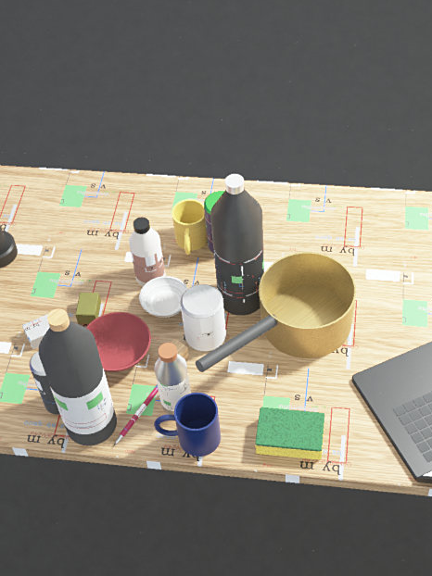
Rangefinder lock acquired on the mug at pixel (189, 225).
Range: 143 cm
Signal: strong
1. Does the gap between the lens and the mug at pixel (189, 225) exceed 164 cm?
no
